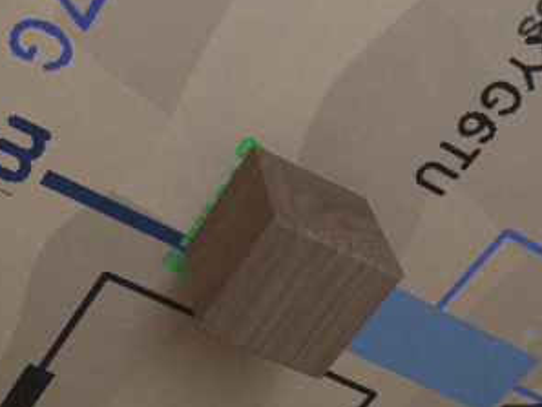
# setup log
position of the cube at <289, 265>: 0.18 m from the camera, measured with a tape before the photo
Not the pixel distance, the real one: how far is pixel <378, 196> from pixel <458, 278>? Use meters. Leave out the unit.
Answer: 0.037
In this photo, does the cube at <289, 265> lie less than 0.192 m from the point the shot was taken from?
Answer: yep
